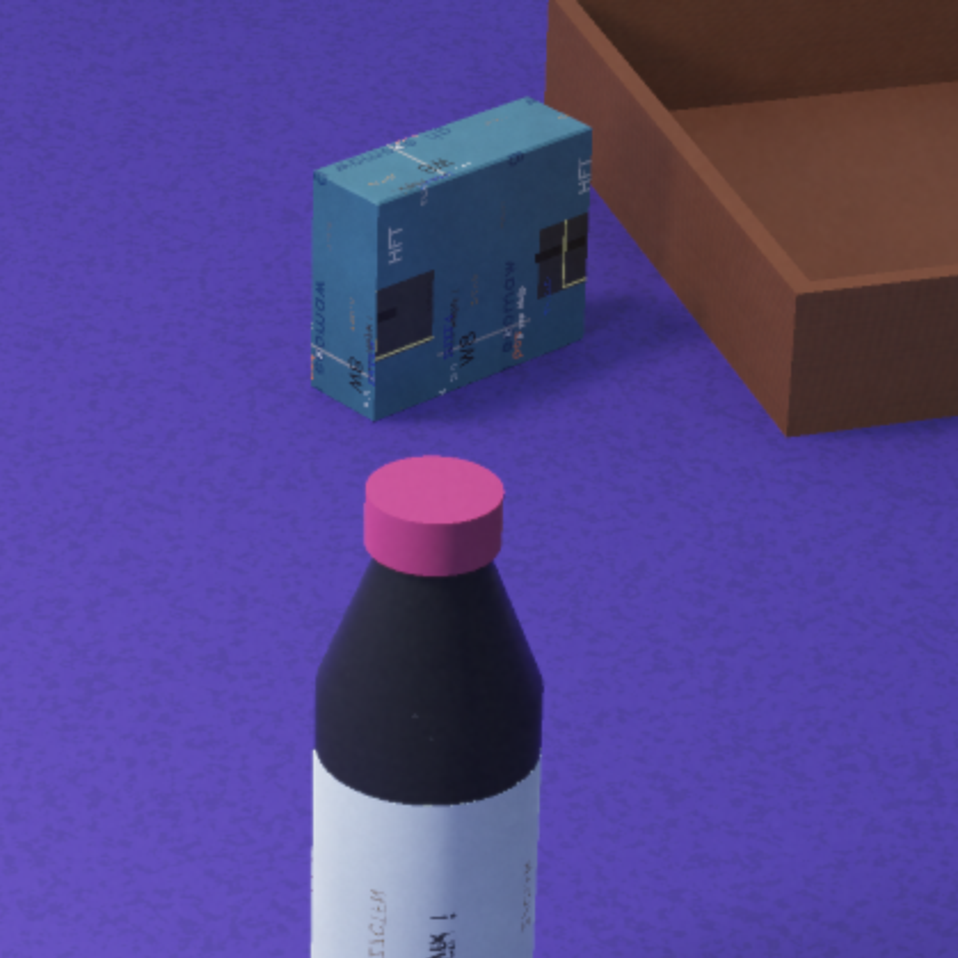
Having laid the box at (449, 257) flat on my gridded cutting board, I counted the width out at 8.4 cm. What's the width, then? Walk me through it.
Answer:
True span ≈ 8.4 cm (your figure)
Answer: 8.4 cm
